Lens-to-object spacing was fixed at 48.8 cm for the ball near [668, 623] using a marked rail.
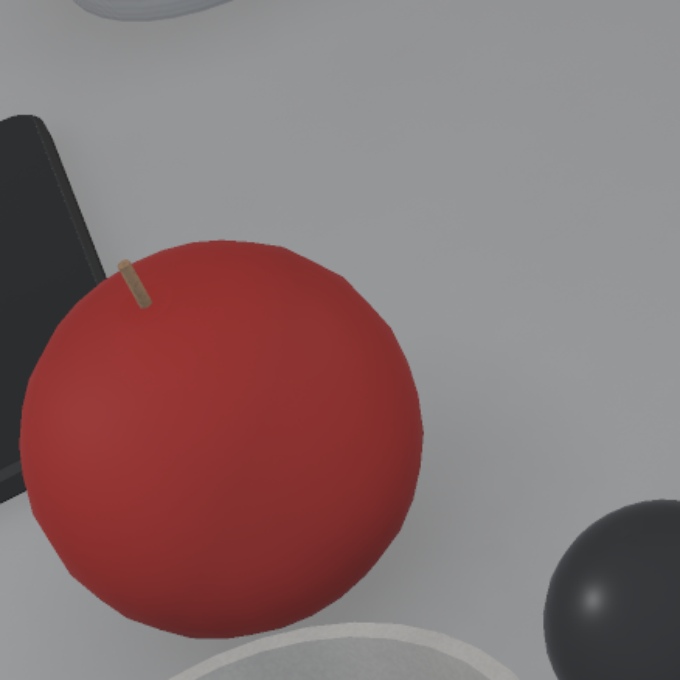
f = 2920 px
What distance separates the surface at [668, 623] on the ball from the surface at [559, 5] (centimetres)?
25.3 cm.
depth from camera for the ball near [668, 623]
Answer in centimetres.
48.8 cm.
